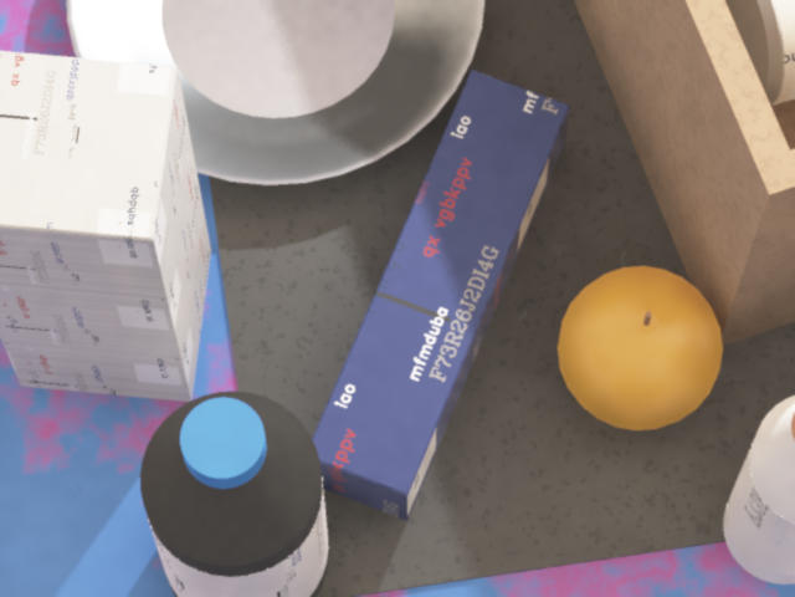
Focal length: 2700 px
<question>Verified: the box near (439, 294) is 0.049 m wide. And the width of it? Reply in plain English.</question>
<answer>The answer is 0.049 m.</answer>
